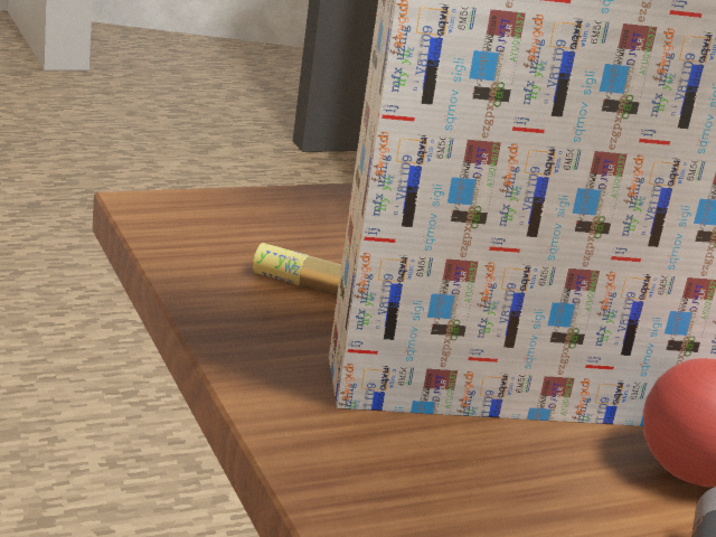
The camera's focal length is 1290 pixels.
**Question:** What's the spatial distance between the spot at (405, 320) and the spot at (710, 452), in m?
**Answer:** 0.153m.

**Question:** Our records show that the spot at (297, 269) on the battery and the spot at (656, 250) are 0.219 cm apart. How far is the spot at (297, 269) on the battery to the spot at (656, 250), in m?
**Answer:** 0.219 cm can't be right. It looks like about 0.219m.

